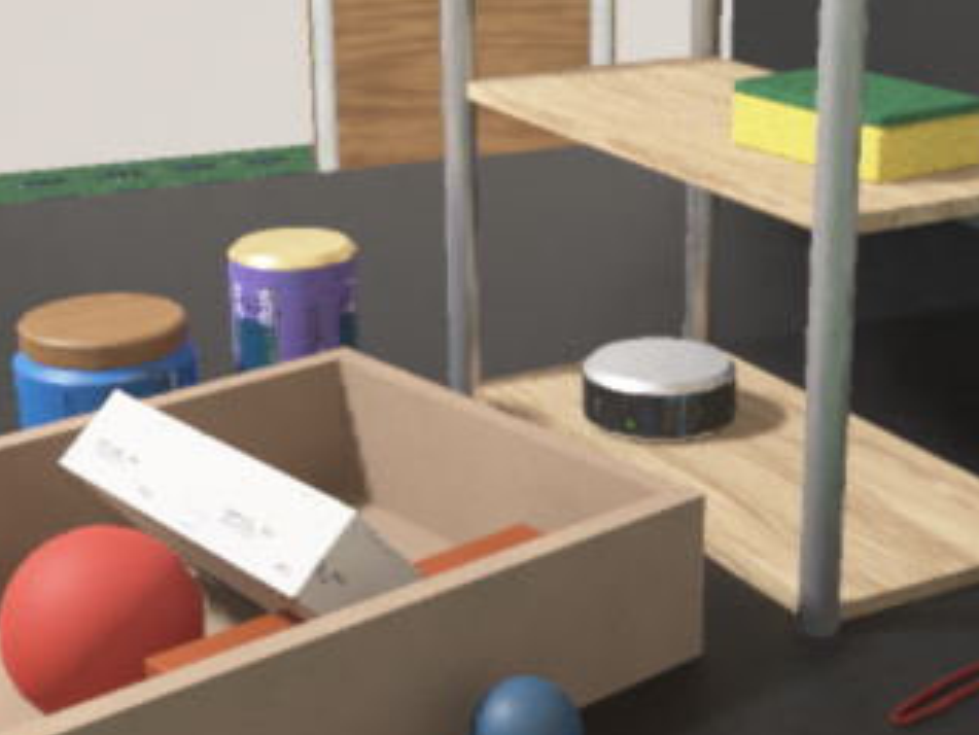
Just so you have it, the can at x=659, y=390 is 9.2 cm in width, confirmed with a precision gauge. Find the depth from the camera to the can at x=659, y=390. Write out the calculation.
Actual size = 9.2 cm, as given
Edge pixels: (585, 392), (733, 392)
Size in the image = 733 - 585 = 148 px
Focal length ~ 1970 px
Depth = focal length * actual size / size in the image = 1970 * 9.2 / 148 = 122.5 cm
